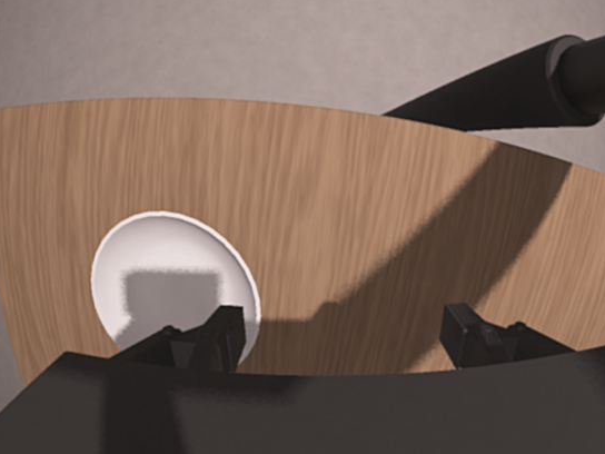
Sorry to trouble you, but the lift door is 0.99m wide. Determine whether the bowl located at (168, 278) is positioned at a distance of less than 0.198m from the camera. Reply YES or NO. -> NO
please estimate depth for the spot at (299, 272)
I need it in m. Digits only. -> 0.293
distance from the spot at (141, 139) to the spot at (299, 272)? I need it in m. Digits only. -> 0.18
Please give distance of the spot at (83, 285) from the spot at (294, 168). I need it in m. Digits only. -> 0.246
